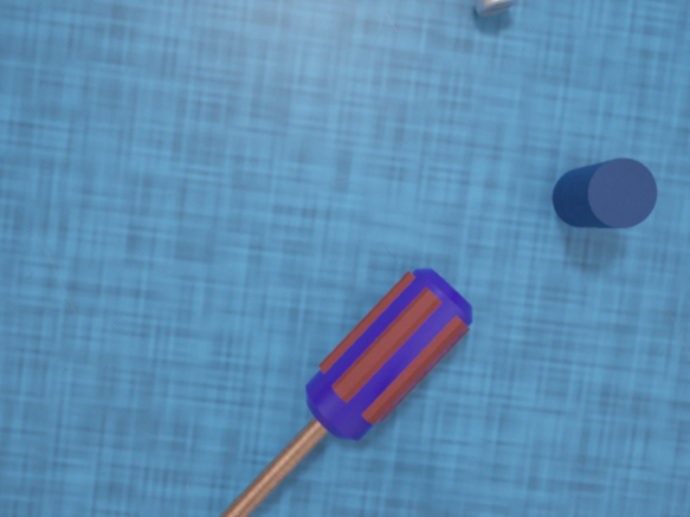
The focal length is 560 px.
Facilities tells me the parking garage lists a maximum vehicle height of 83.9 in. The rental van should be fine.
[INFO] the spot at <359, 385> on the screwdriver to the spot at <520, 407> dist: 2.3 in.
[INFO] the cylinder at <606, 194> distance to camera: 5.7 in.
